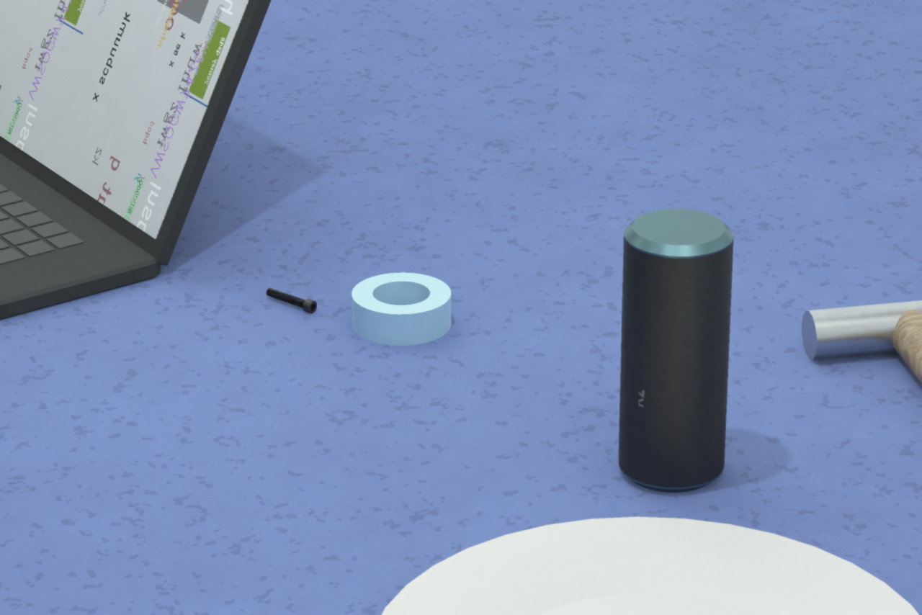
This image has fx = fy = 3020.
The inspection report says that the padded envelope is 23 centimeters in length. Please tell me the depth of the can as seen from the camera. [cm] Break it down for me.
Real span: about 14.1 cm
Endpoints: (668, 492), (679, 208)
Span in the image = sqrt((679 - 668)^2 + (492 - 208)^2) = 284 px
Distance from the camera = focal length * real span / span in the image = 3020 * 14.1 / 284 = 149.9 cm
